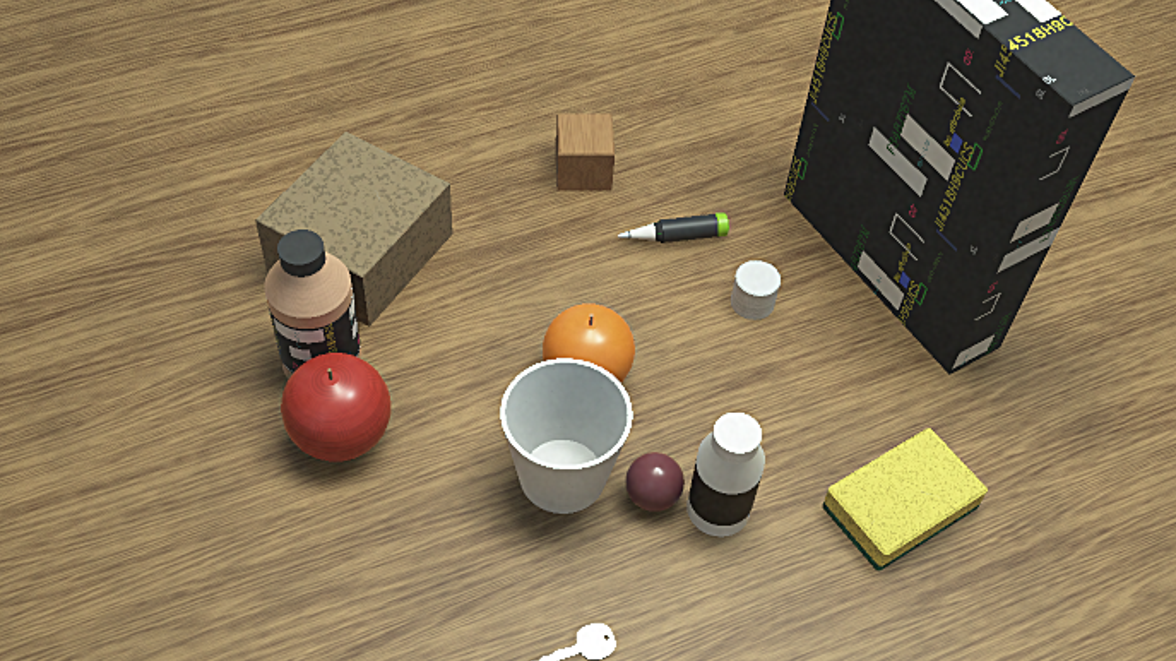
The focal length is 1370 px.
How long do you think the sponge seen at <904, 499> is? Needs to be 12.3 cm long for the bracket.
9.7 cm

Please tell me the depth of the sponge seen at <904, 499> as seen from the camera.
91.9 cm

